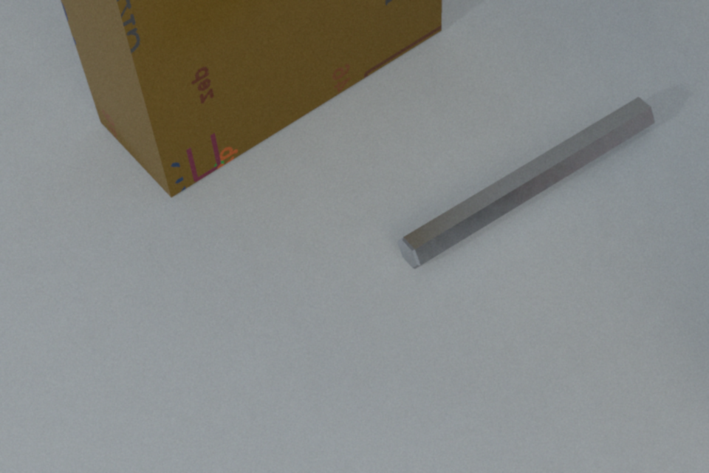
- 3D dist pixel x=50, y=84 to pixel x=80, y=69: 0.01 metres
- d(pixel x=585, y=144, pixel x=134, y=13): 0.12 metres
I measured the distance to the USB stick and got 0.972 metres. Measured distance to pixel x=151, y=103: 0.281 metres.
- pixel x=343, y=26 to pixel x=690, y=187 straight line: 0.1 metres
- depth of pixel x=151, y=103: 0.281 metres
